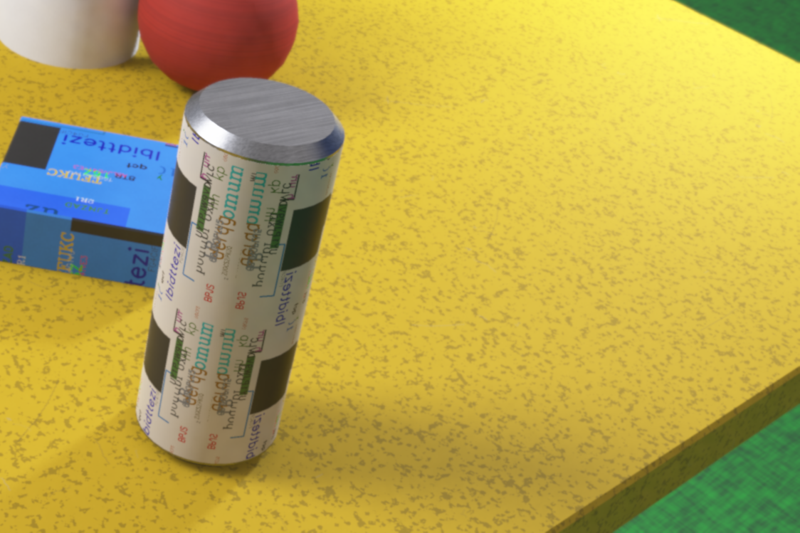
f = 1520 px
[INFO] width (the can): 2 inches.
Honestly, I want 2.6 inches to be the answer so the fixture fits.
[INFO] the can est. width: 2 inches.
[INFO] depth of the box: 24.6 inches.
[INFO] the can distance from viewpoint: 19.5 inches.
